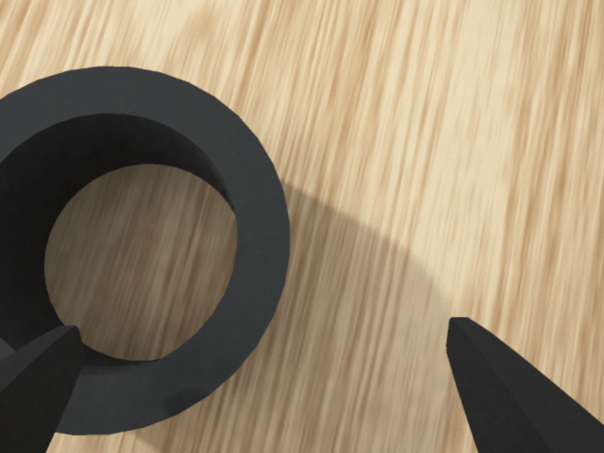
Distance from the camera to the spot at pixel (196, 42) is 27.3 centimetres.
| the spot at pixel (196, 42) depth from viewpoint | 27.3 centimetres |
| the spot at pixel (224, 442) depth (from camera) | 23.4 centimetres |
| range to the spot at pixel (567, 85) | 28.4 centimetres |
